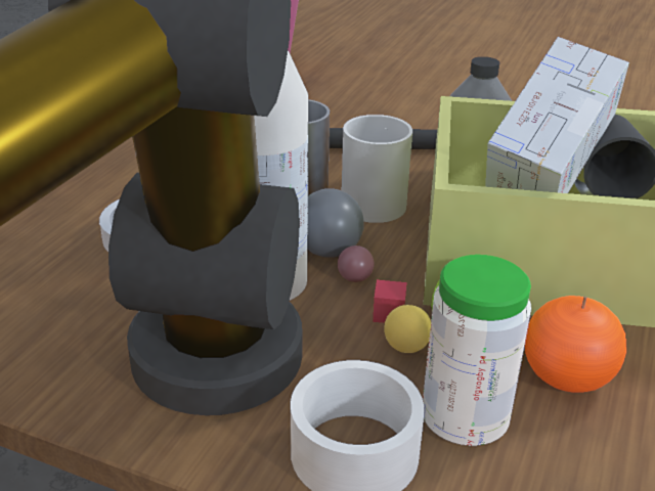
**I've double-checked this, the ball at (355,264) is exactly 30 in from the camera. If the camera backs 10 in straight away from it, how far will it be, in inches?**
40 in

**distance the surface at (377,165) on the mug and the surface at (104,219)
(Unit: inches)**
~10.9 in

